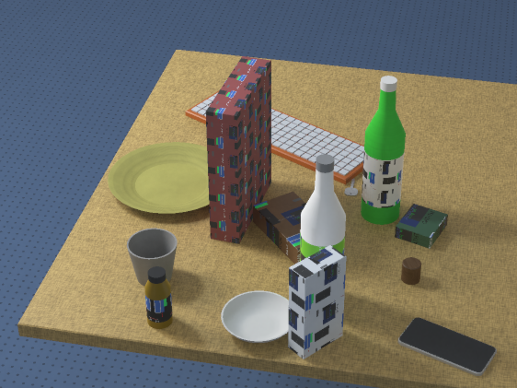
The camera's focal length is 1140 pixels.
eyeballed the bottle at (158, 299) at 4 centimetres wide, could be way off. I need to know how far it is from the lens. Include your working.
Real size ≈ 4.2 cm
Opposite edges: (145, 298), (170, 296)
Size in the image = √((170 − 145)² + (298 − 296)²) = 25 px
Distance = focal length × real size / size in the image = 1140 × 4.2 / 25 = 191.5 cm
